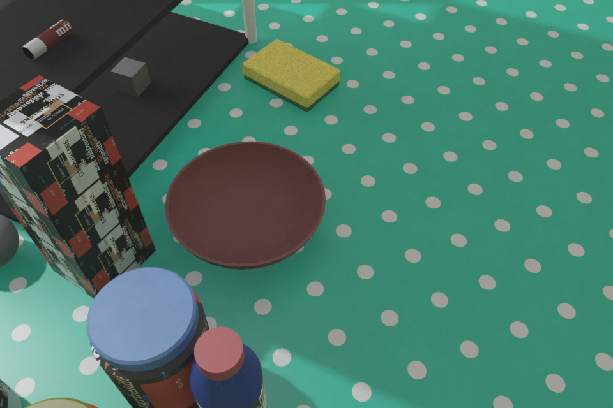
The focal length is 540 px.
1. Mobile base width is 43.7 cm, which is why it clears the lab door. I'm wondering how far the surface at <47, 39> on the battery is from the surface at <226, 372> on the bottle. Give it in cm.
36.5
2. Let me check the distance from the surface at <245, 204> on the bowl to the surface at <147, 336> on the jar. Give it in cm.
23.7
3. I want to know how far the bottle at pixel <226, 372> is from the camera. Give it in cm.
32.8
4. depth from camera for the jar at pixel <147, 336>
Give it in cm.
36
